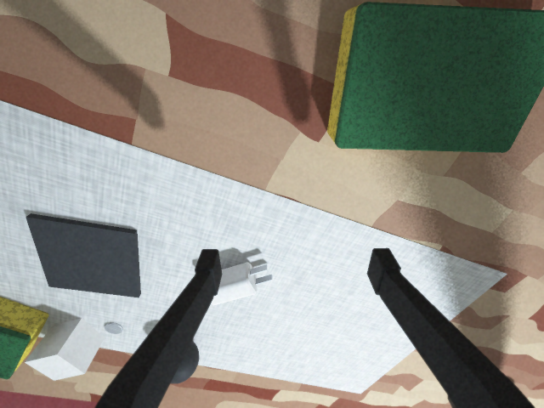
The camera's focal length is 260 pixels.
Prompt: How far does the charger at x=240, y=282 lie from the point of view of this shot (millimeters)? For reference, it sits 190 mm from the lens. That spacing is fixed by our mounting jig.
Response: 190 mm

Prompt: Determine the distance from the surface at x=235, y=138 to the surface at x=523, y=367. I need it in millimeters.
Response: 429 mm

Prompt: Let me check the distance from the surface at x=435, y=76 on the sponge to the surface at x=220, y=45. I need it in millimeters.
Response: 104 mm

